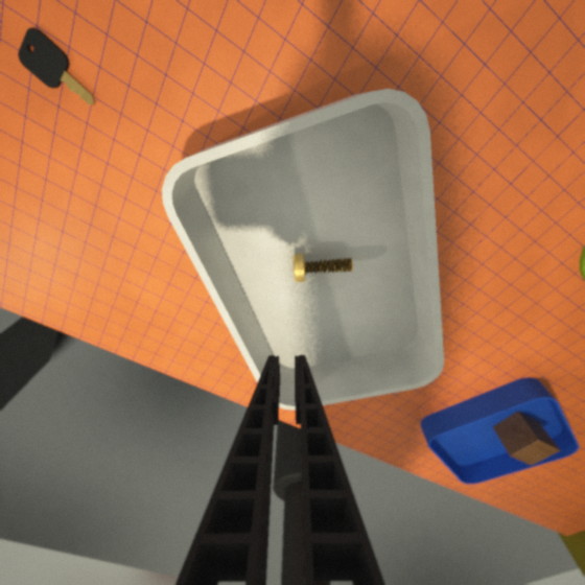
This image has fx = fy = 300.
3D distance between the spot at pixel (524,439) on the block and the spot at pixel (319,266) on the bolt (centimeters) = 31.1
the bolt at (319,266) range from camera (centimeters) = 23.6
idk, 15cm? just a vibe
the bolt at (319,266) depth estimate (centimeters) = 23.6
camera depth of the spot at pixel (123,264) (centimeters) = 26
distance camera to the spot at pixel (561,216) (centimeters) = 23
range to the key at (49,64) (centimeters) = 18.4
